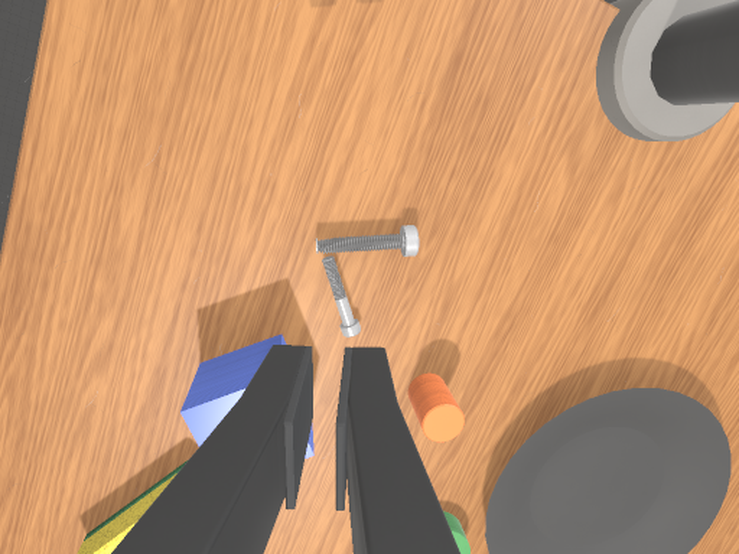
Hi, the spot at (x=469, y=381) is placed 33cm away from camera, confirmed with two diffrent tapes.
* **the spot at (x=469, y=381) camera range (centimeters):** 33
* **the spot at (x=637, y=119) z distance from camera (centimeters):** 27
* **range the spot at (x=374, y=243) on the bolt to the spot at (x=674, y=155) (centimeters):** 20
